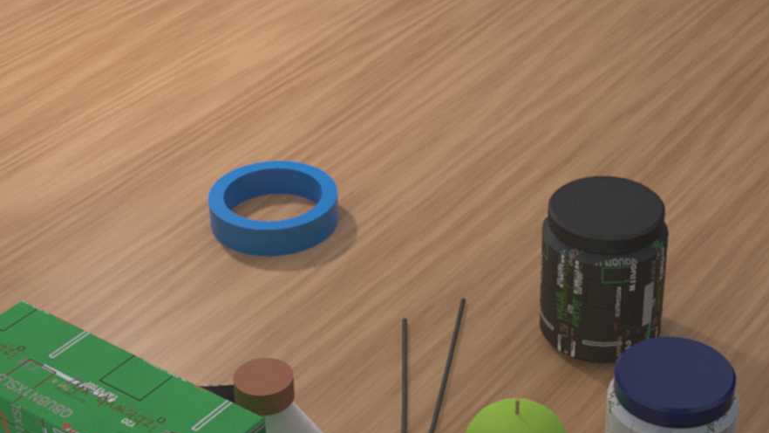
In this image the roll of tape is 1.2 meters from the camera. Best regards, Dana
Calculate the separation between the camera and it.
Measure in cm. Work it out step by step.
Depth = 120.0 cm (your figure)
There's nothing to calculate: the depth is 120.0 cm.
